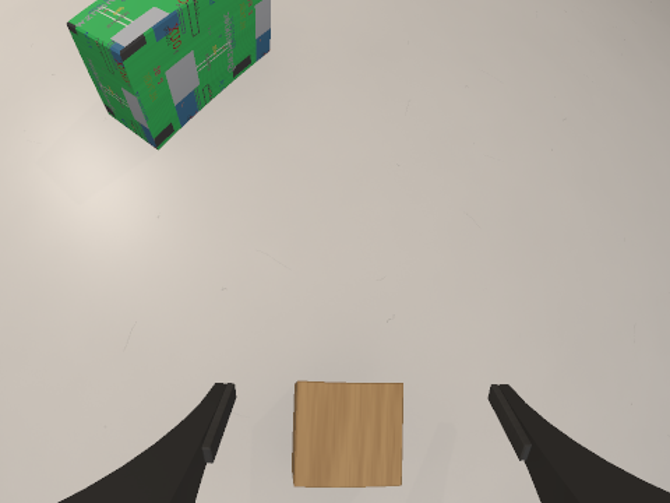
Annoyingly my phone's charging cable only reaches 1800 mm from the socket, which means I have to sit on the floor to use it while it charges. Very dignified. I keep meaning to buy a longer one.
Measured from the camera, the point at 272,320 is 142 mm away.
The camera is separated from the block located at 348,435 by 105 mm.
